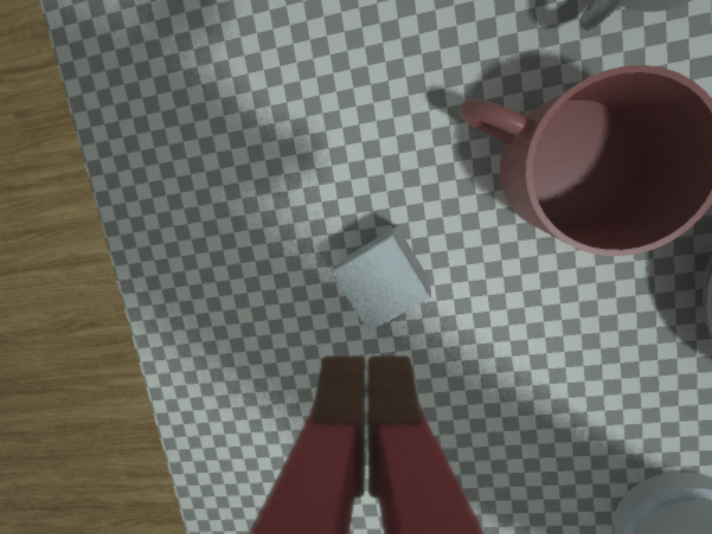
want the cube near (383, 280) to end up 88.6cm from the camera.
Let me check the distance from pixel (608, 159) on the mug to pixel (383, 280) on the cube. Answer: Around 16cm, point to point.
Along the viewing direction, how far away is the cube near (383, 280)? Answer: The camera is 27.2cm from the cube near (383, 280).
